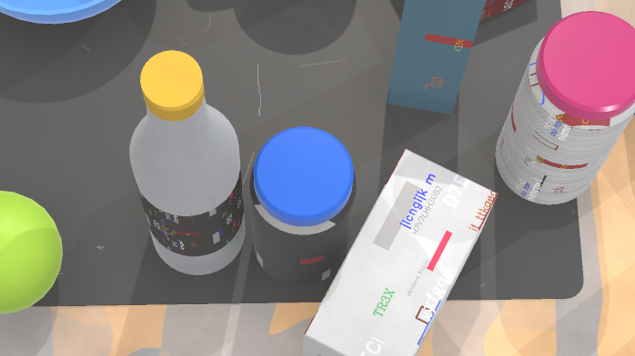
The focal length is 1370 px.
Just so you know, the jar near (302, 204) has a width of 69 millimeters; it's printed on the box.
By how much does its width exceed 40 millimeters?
Going by the figure you gave, it's 29 millimeters.
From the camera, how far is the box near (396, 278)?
The depth is 959 millimeters.
